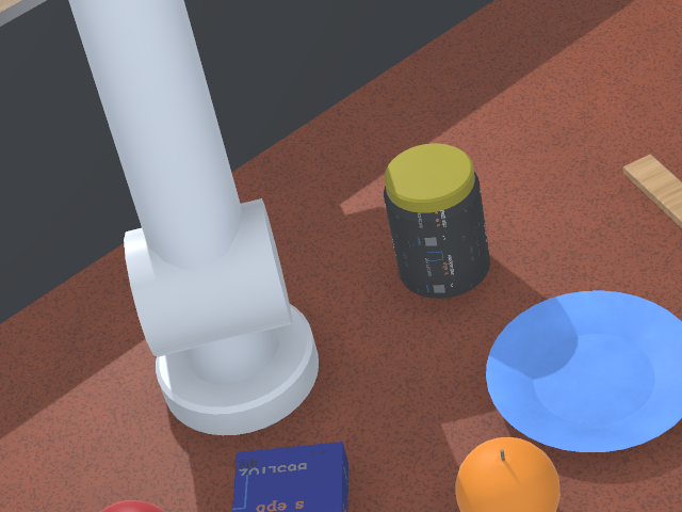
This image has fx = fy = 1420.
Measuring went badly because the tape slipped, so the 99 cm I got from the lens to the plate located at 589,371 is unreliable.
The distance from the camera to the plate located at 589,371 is 114 cm.
